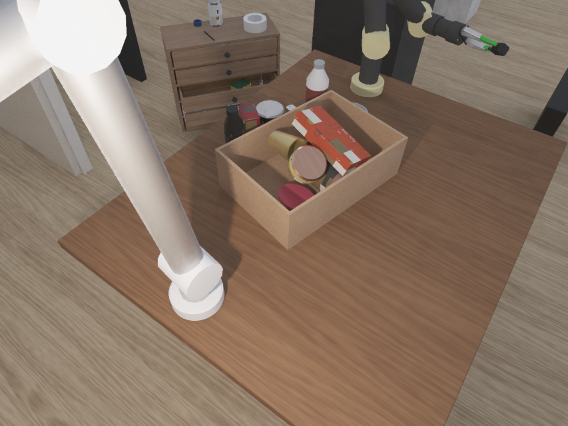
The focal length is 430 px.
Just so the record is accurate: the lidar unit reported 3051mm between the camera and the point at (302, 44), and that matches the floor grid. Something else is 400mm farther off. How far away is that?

3451mm

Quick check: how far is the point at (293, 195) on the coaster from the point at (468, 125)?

613mm

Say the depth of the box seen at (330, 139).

977mm

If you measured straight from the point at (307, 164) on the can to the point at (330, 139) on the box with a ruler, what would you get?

84mm

